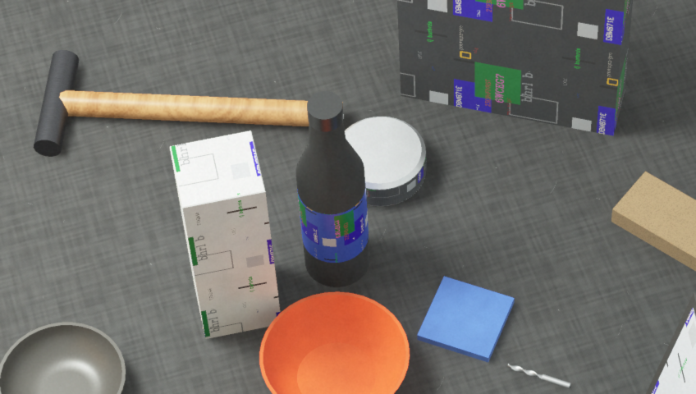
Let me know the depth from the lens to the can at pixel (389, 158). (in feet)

7 feet.

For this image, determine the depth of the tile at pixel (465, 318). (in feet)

6.7 feet.

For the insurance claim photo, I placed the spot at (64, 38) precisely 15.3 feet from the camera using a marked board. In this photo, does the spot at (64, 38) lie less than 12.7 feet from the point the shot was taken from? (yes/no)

No.

